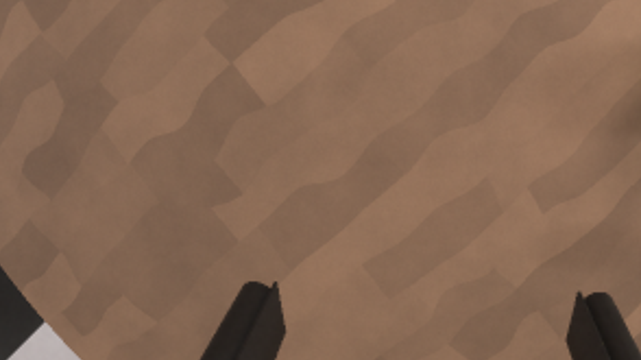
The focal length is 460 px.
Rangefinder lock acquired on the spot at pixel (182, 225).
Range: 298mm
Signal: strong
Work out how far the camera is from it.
298mm.
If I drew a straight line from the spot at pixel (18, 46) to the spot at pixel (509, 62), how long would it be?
About 337mm.
